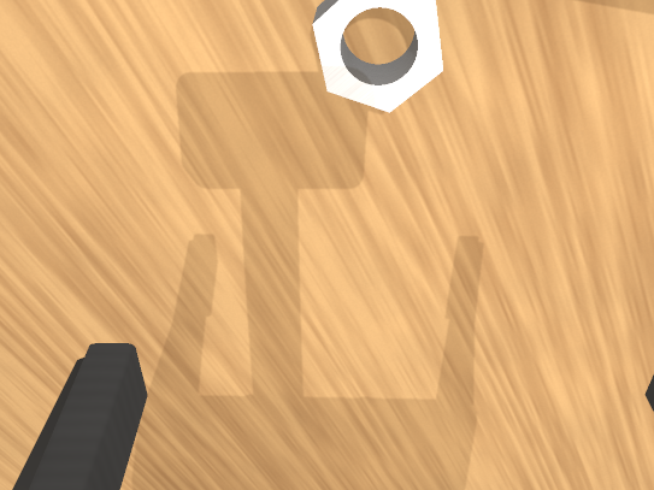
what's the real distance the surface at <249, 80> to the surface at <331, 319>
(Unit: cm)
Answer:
approx. 9.8 centimetres
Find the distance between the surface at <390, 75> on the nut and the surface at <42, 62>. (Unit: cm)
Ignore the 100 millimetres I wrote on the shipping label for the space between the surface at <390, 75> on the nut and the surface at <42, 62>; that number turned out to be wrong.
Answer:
approx. 10.5 centimetres
